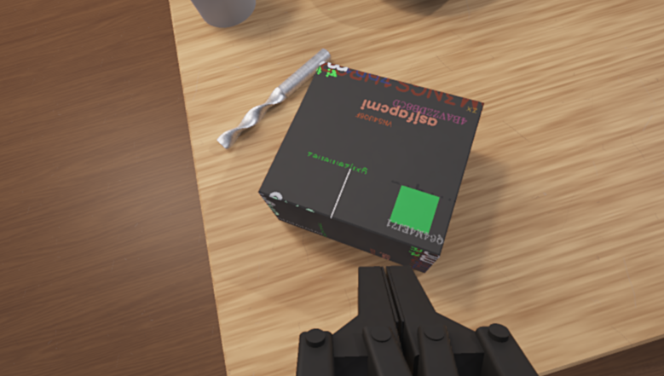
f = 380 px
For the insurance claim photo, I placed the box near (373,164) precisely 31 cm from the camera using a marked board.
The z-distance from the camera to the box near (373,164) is 31 cm.
